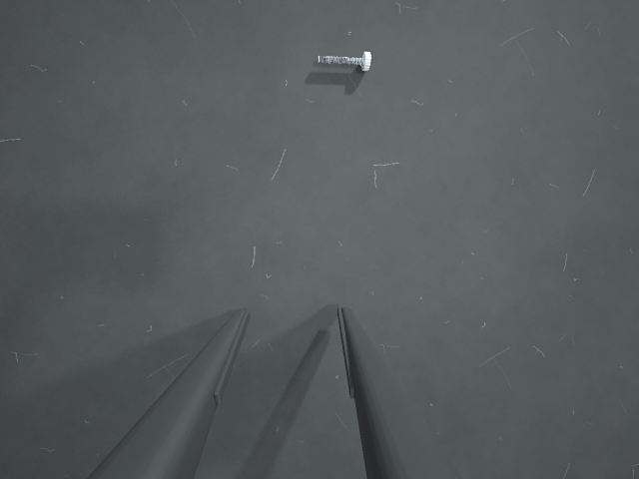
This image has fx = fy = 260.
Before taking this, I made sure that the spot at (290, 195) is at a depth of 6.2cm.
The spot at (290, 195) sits 6.2cm from the camera.
